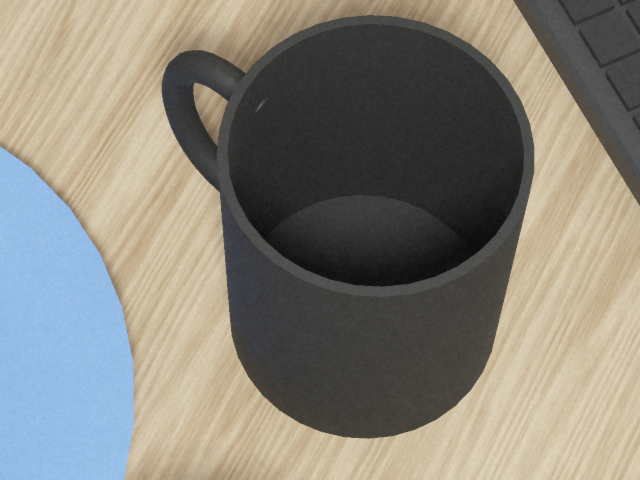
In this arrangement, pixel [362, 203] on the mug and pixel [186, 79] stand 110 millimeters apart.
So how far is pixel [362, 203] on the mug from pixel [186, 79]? 110 millimeters
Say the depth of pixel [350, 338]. 603 millimeters
